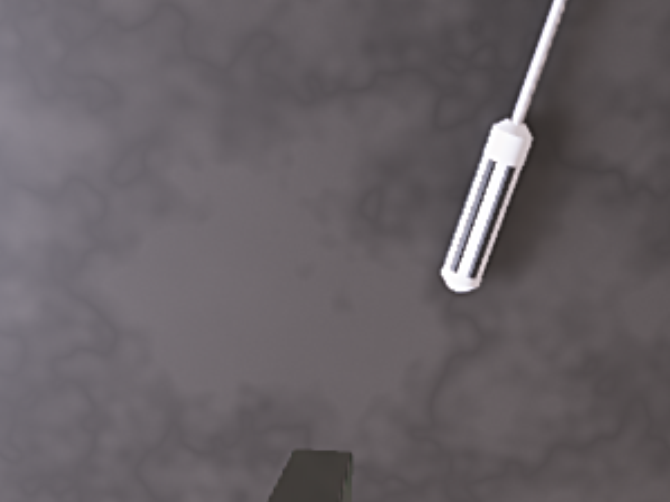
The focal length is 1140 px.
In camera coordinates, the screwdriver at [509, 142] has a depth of 28 cm.
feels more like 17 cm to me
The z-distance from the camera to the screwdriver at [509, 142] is 28 cm.
